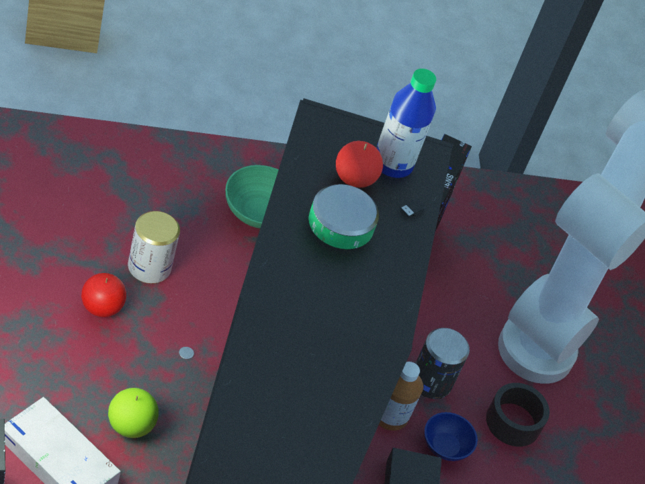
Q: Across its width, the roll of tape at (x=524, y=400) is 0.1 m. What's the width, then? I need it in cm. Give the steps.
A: Actual size ≈ 10.0 cm (given)
So the width is 10.0 cm.
